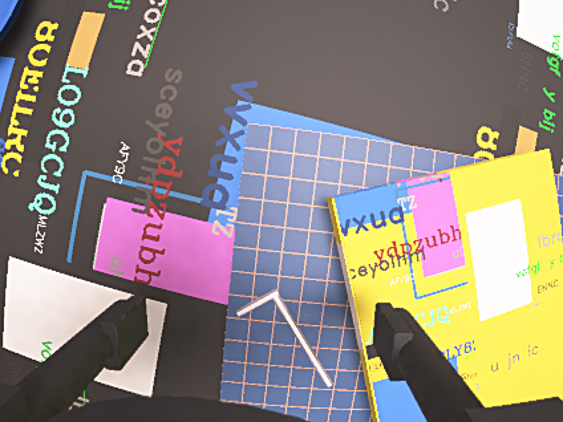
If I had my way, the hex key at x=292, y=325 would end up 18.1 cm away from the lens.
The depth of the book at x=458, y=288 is 19.4 cm.
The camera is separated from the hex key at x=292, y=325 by 20.4 cm.
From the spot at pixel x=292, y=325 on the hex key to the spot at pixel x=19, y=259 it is 15.2 cm.
